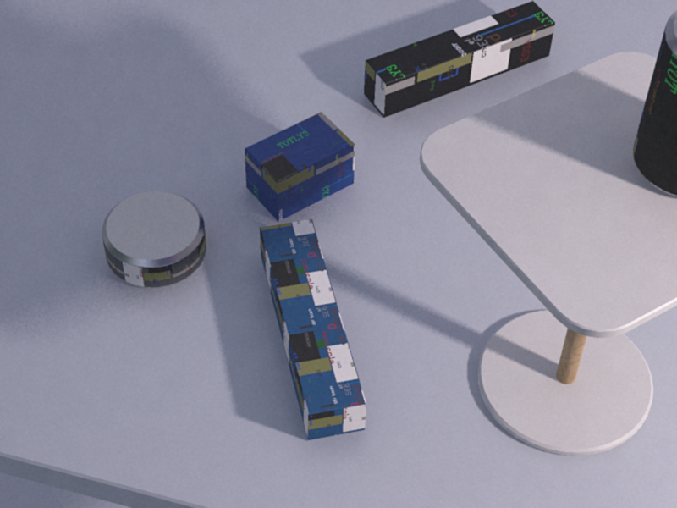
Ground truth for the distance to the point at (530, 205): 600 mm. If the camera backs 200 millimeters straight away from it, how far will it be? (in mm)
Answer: 800
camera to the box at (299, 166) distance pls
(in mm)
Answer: 799
